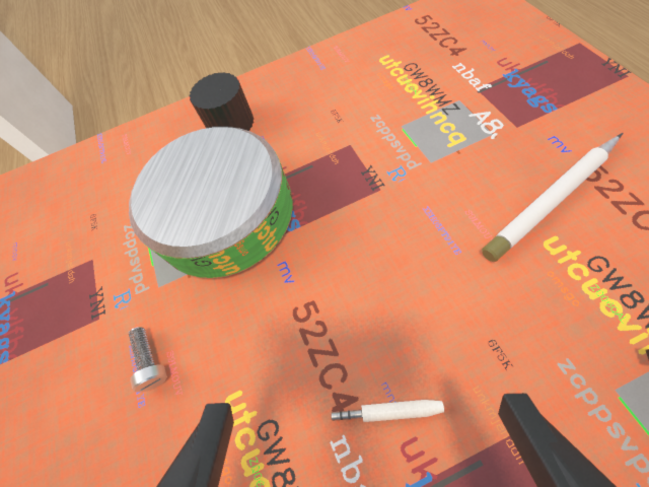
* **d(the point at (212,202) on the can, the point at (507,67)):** 22 centimeters.
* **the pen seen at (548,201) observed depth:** 18 centimeters.
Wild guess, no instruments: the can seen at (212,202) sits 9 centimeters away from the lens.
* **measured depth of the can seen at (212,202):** 18 centimeters.
